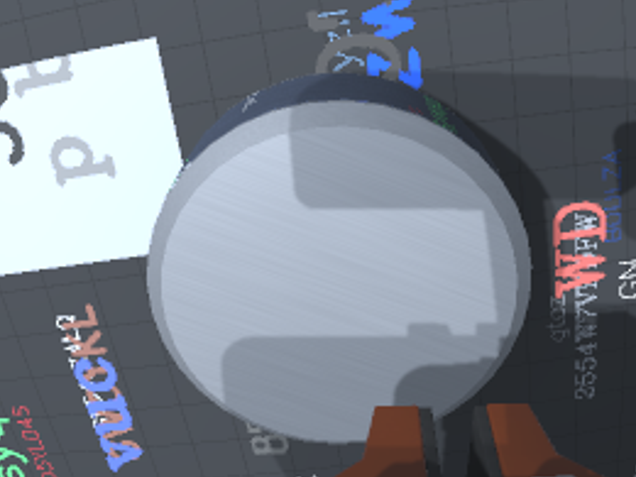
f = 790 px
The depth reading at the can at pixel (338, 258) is 0.16 metres.
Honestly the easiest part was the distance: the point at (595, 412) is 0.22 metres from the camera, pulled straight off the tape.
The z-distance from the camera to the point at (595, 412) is 0.22 metres.
